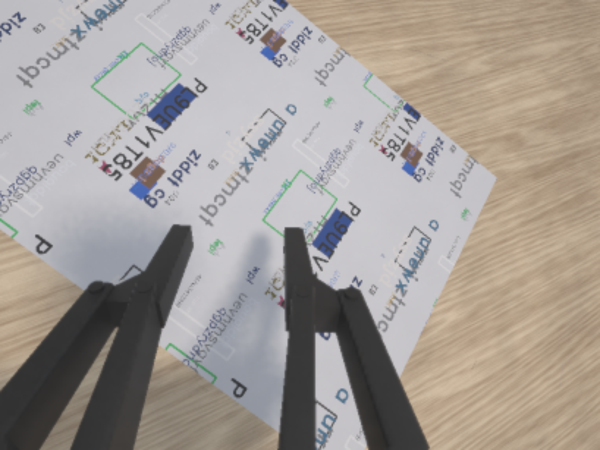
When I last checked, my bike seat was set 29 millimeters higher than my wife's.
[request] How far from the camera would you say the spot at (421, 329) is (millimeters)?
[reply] 204
